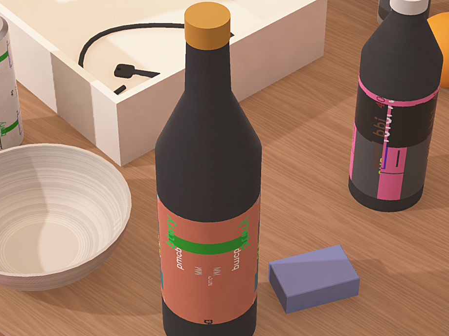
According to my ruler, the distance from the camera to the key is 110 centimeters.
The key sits 110 centimeters from the camera.
